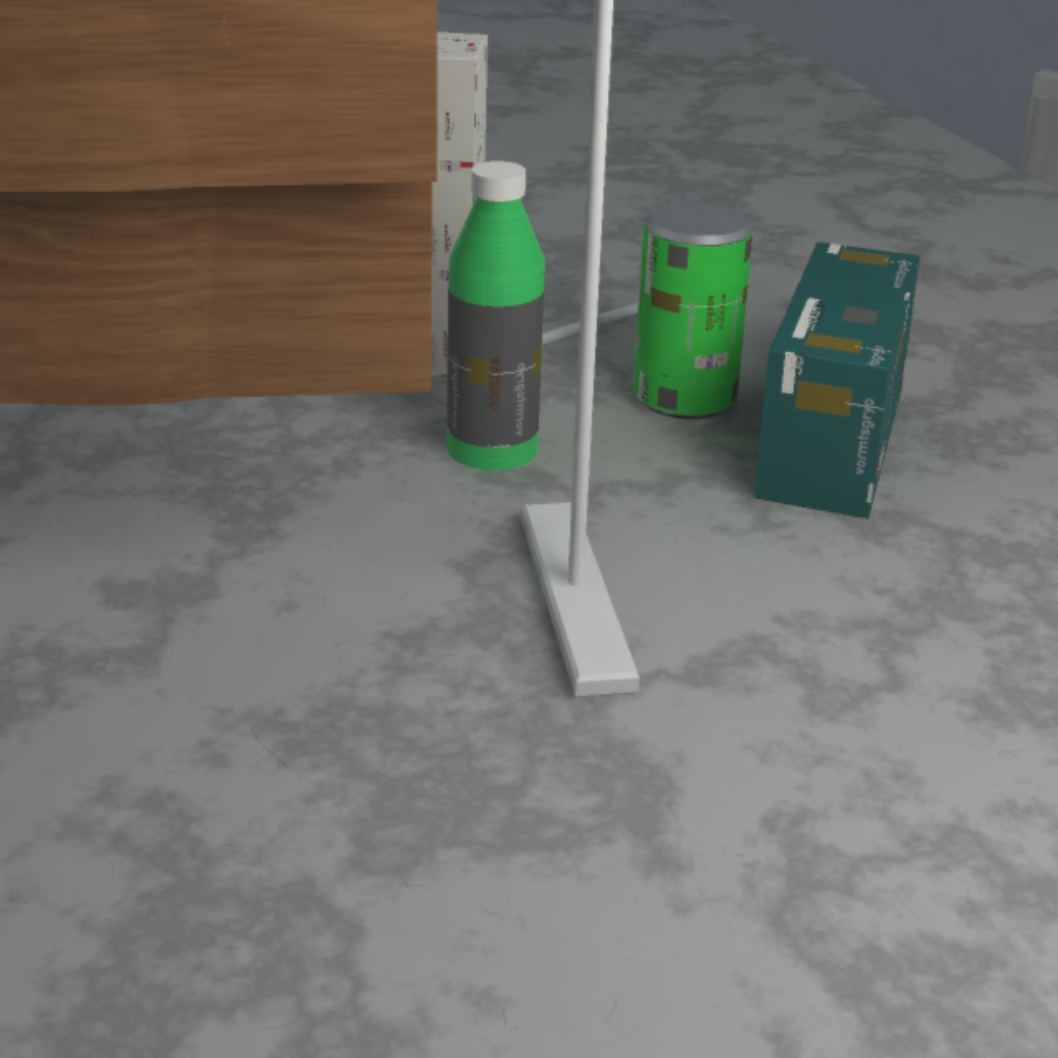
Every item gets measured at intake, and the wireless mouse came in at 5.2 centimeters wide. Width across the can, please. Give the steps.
Distance from the camera ≈ 101.6 cm
Opposite edges: (639, 306), (745, 314)
Apparent size = sqrt((745 - 639)^2 + (314 - 306)^2) = 106 px
Focal length ≈ 1670 px
Real size = distance from the camera * apparent size / focal length = 101.6 * 106 / 1670 = 6.4 cm
